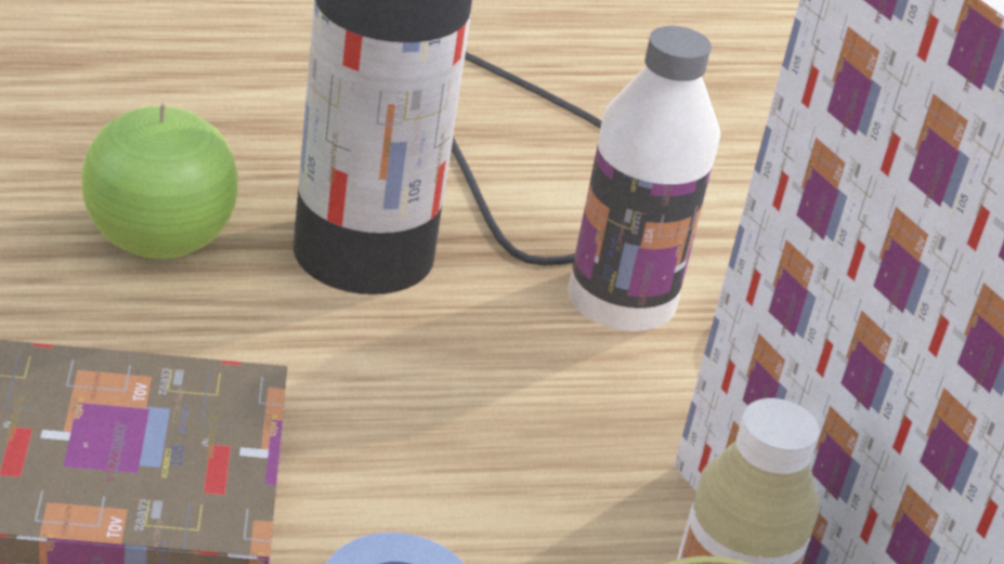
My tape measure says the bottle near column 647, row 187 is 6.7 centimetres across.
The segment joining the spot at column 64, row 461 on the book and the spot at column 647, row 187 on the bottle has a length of 37 centimetres.
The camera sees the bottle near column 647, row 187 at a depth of 109.9 centimetres.
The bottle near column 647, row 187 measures 6.7 centimetres across.
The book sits 99 centimetres from the camera.
